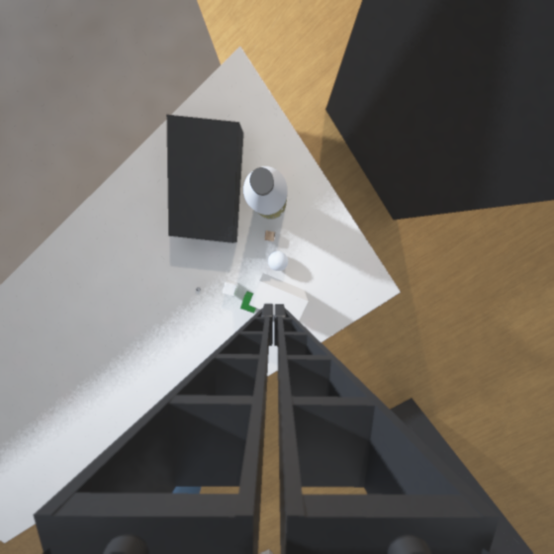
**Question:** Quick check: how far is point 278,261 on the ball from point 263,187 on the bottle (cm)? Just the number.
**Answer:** 18.1

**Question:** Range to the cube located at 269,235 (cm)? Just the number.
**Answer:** 41.2

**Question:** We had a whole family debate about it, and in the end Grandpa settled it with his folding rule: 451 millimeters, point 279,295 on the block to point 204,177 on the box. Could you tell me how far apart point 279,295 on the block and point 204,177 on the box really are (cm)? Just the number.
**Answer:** 45.1

